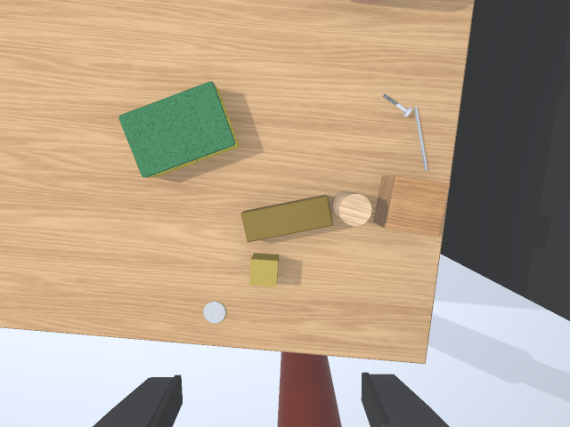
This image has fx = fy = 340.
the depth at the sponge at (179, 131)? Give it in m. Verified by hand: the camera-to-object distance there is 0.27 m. Based on your figure, 0.27 m.
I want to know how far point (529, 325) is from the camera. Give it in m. 0.998 m.
